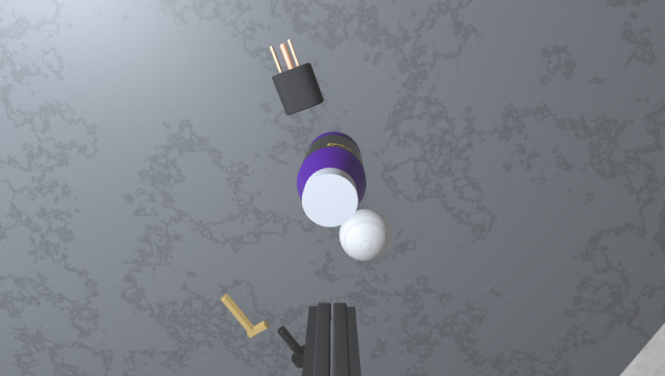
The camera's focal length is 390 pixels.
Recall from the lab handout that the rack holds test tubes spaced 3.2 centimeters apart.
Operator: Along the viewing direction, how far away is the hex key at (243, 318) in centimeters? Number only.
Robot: 34.2
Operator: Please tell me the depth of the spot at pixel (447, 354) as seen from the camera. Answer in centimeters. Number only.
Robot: 35.5
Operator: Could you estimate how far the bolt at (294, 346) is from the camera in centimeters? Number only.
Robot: 34.1
